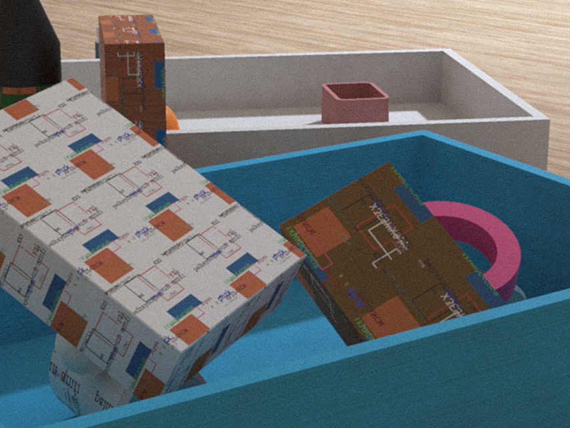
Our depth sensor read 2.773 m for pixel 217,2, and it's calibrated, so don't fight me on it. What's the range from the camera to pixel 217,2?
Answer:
It's 2.773 m, as stated.
